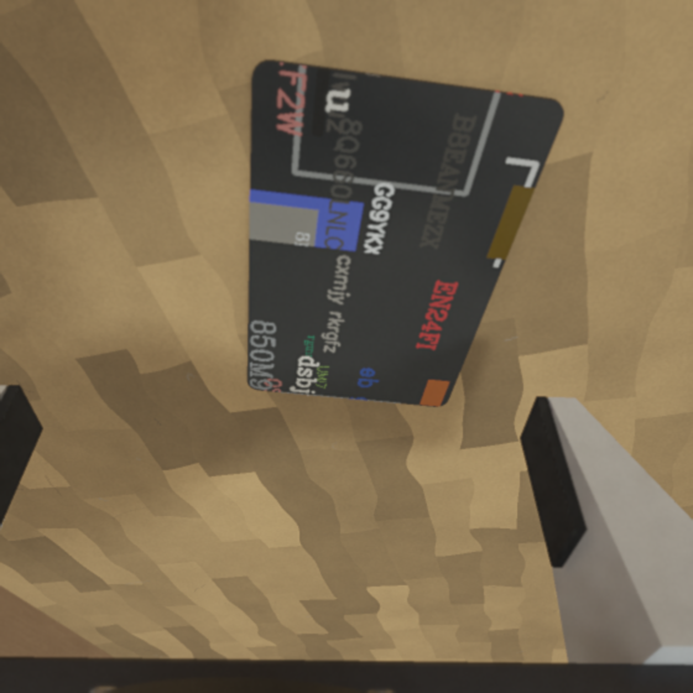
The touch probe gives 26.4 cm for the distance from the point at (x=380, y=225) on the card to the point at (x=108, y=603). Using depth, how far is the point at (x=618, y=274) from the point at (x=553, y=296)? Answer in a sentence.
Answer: In the real scene, the point at (x=618, y=274) and the point at (x=553, y=296) are separated by 1.5 cm, point to point.
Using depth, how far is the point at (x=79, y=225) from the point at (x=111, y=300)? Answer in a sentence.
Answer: Measured in 3D, the distance from the point at (x=79, y=225) to the point at (x=111, y=300) is 2.3 cm.
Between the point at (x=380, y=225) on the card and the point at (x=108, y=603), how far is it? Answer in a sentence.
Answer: In the real scene, the point at (x=380, y=225) on the card and the point at (x=108, y=603) are separated by 26.4 cm, point to point.
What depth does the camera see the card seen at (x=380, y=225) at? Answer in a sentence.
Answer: The camera is separated from the card seen at (x=380, y=225) by 13.4 cm.
